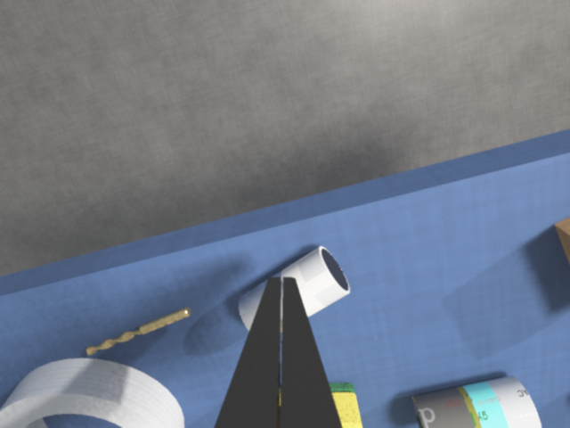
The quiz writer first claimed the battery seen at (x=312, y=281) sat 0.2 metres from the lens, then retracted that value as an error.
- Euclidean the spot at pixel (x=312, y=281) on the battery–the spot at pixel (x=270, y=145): 0.72 metres
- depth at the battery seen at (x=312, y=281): 0.17 metres
